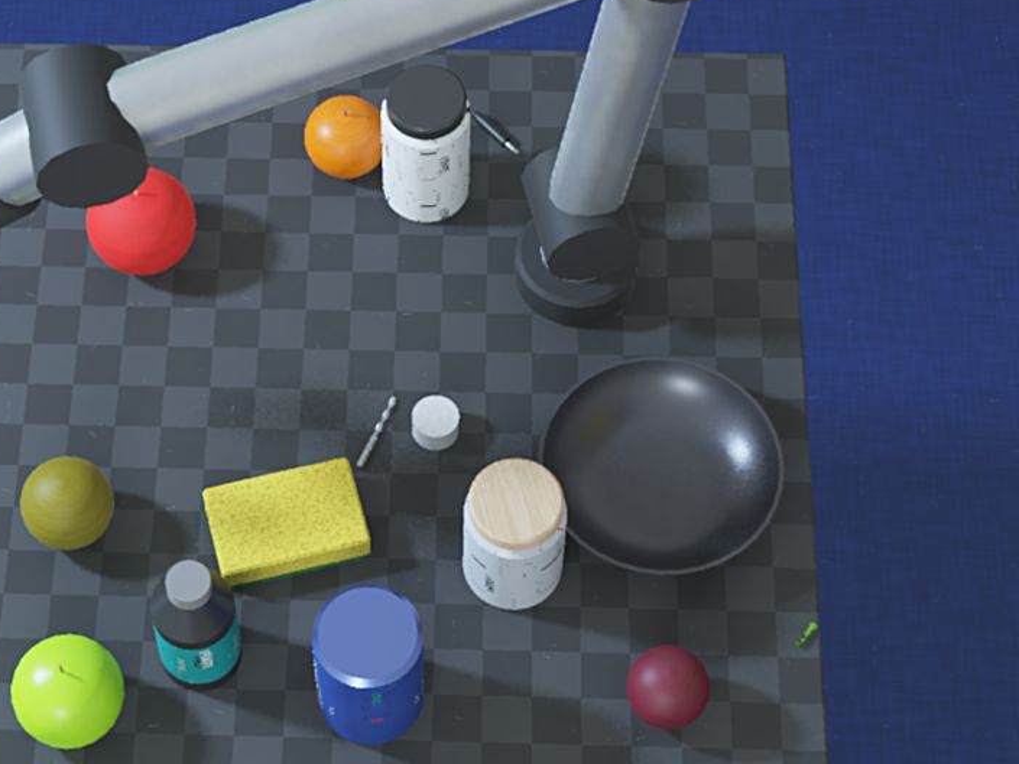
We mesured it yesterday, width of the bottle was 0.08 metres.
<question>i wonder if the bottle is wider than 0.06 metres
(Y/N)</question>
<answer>Y</answer>
